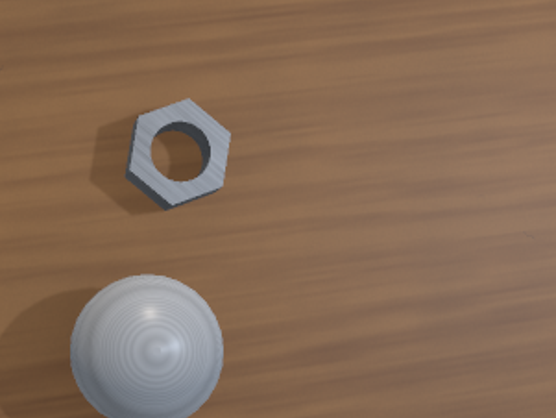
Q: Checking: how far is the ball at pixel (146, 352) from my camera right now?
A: Estimated at 0.28 metres.
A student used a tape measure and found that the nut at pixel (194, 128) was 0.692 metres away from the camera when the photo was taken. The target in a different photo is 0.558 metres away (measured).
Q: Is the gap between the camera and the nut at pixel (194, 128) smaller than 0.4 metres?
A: No
